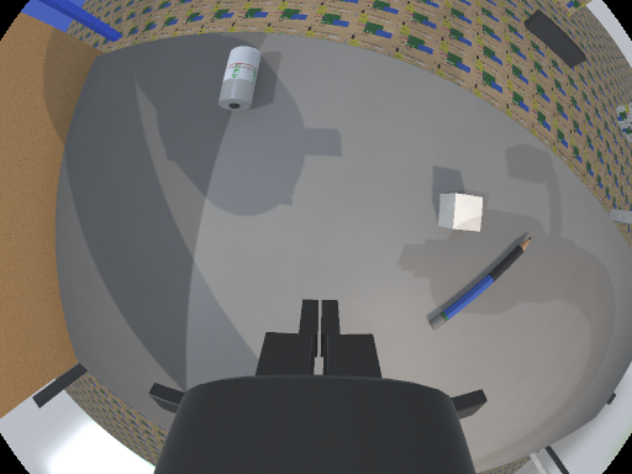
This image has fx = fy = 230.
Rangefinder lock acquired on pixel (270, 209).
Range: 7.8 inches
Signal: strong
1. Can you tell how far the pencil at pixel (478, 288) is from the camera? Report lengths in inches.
~7.3 inches
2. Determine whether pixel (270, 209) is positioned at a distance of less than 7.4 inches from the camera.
No
